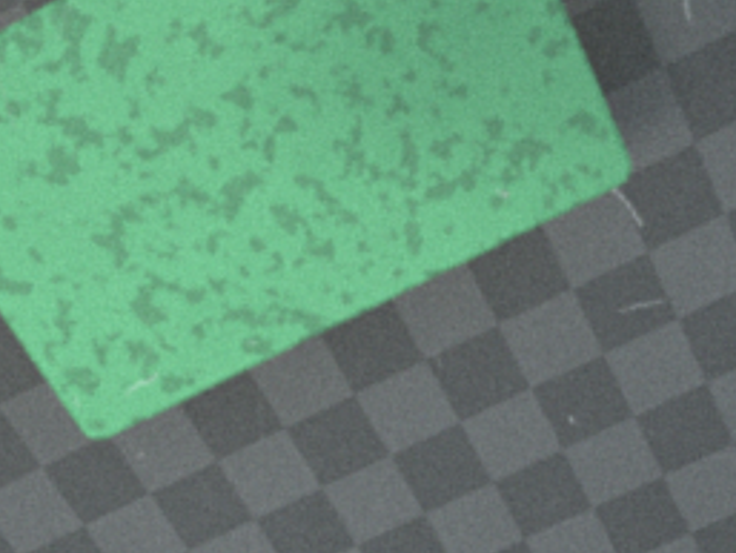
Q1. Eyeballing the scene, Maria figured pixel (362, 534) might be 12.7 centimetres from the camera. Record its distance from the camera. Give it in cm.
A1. Estimated at 24.5 centimetres.

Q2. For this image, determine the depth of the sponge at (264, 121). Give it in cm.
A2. Roughly 17.6 centimetres.

